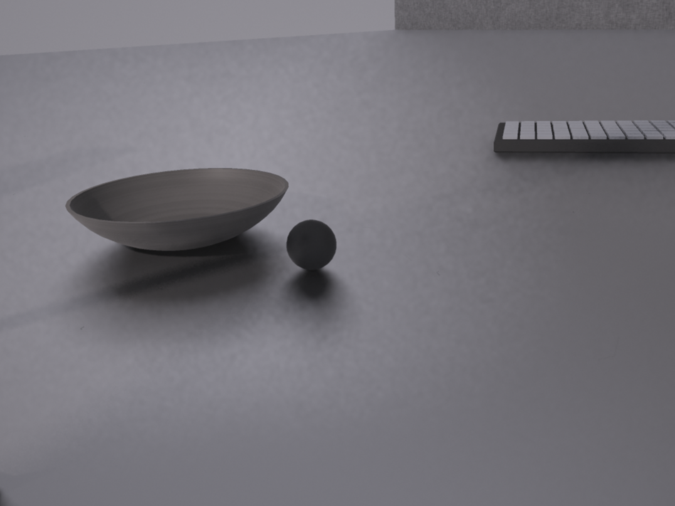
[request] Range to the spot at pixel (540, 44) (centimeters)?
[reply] 270.5 centimeters
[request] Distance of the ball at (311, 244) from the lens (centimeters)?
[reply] 44.2 centimeters
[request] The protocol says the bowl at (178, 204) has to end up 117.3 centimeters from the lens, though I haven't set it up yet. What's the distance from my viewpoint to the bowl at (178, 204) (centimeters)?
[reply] 59.7 centimeters
